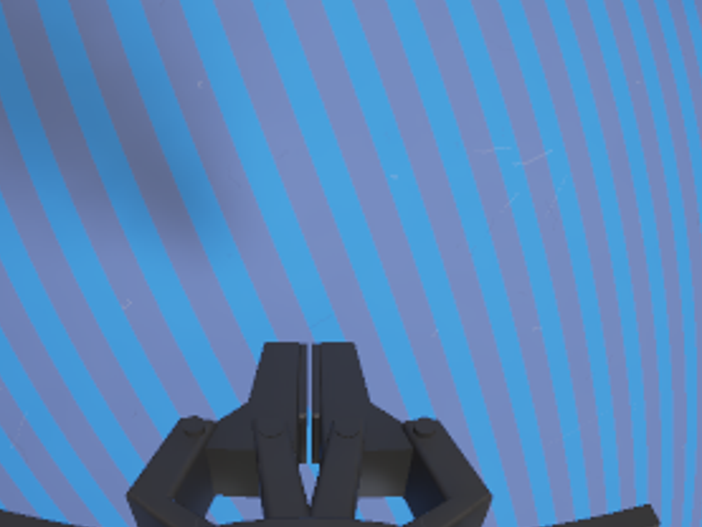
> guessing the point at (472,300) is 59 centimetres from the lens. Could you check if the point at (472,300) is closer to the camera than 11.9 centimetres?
No.
